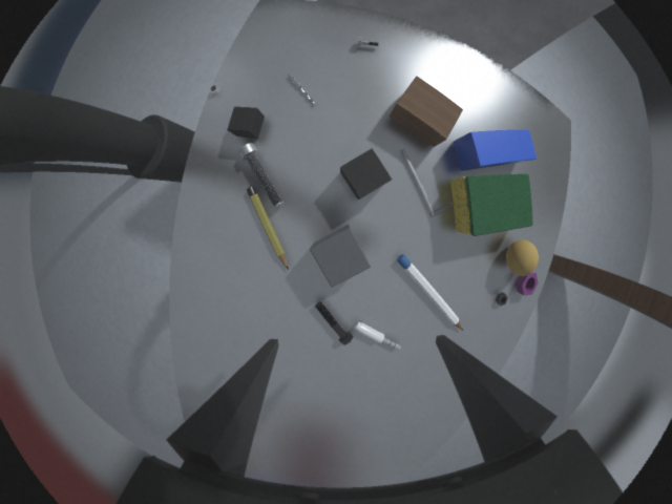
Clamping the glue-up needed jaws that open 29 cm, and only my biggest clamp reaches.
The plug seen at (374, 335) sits 26 cm from the camera.
